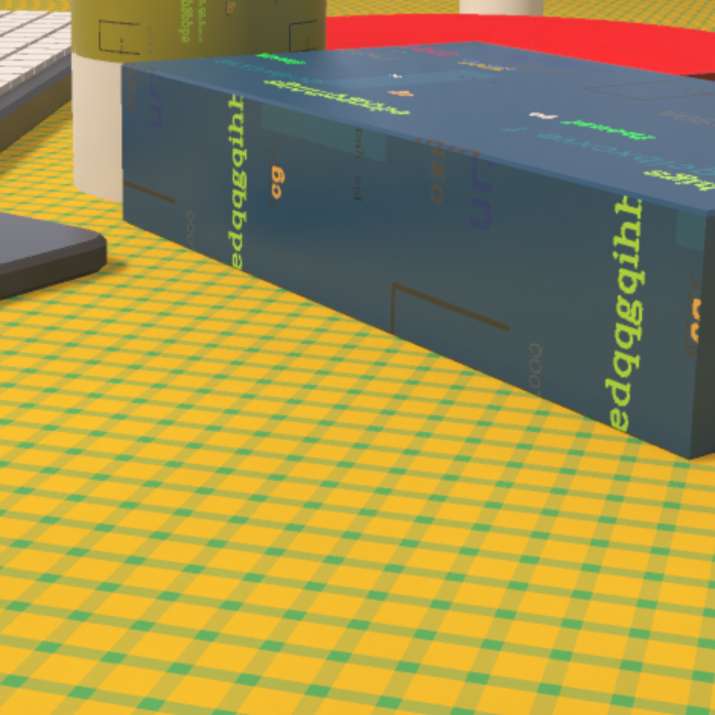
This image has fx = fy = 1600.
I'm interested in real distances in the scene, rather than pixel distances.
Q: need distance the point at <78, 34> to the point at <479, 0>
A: Roughly 15.7 inches.
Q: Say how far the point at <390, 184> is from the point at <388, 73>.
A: Roughly 3.5 inches.
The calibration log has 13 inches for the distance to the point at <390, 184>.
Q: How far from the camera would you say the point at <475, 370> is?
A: Roughly 12.5 inches.
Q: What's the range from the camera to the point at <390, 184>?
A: 13 inches.
